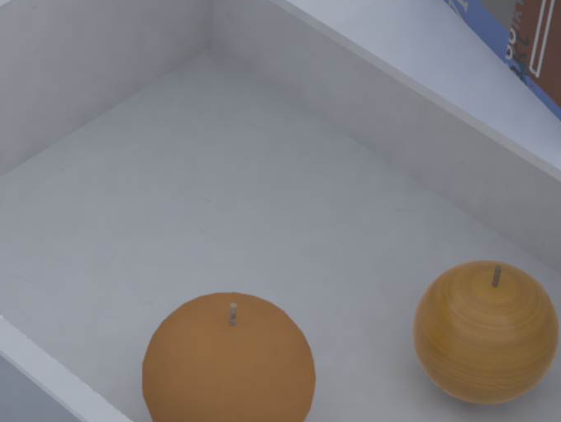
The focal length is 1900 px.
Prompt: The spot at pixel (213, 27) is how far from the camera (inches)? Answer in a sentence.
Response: I'd estimate 36.9 inches.

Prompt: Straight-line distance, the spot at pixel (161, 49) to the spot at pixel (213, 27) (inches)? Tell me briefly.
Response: 1.4 inches

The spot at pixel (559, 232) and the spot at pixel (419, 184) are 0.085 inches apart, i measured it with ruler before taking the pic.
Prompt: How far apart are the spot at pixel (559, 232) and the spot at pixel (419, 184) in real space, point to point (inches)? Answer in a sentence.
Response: I think there's been a mix-up: it looks like 3.1 inches, not 0.085 inches.

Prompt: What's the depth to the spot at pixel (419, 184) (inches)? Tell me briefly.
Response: Approximately 34.8 inches.

